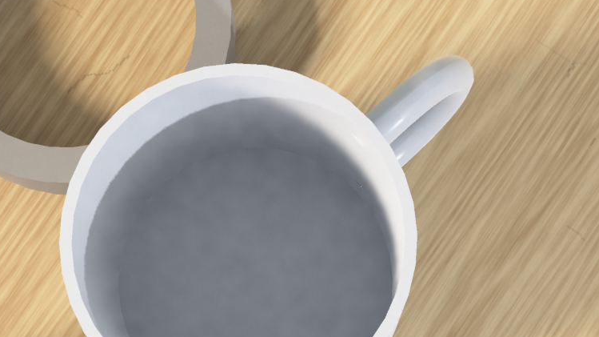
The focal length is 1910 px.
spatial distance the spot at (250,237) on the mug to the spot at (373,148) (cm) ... 10.4
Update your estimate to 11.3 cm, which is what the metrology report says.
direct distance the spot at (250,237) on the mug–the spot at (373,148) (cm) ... 11.3
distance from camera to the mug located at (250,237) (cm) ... 62.2
